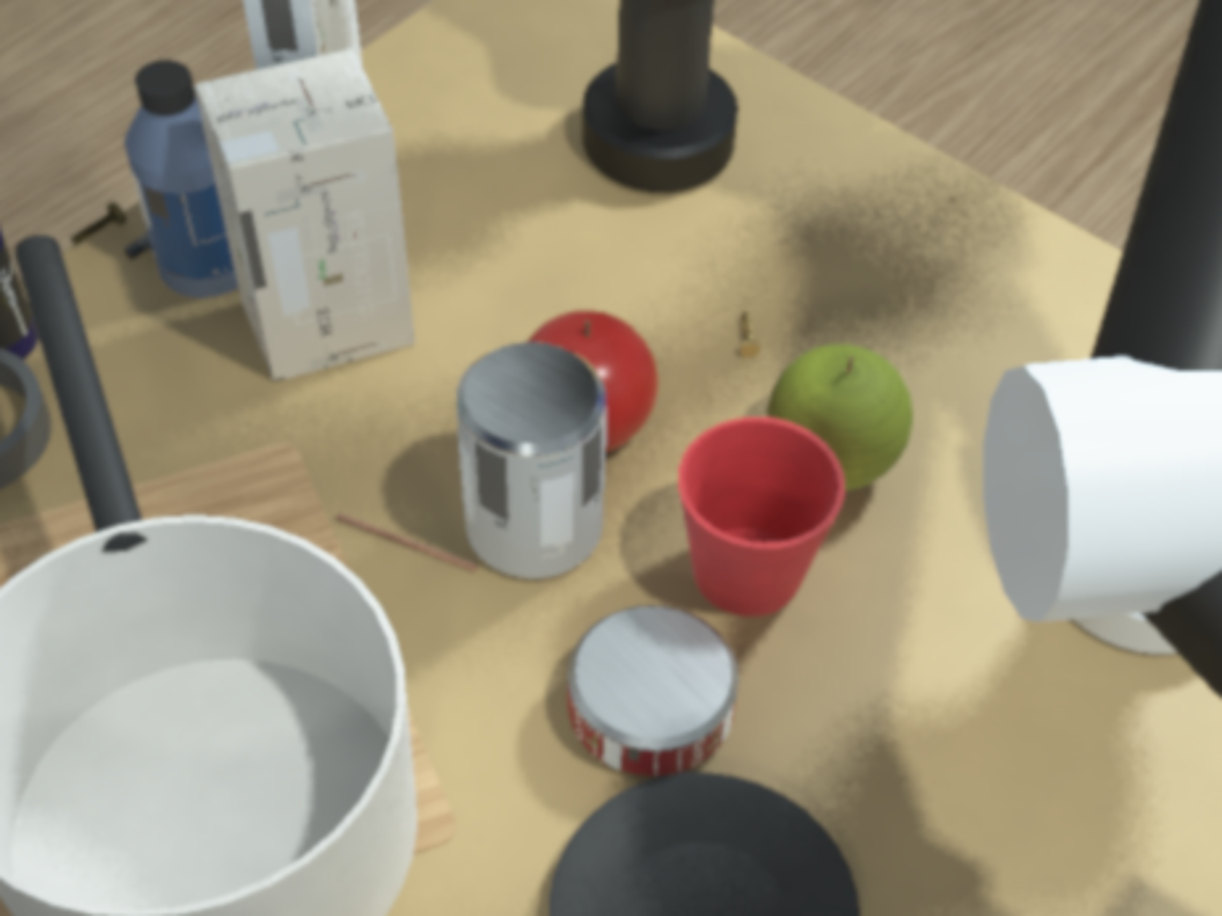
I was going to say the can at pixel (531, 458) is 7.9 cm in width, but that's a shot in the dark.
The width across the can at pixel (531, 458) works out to 7.1 cm.
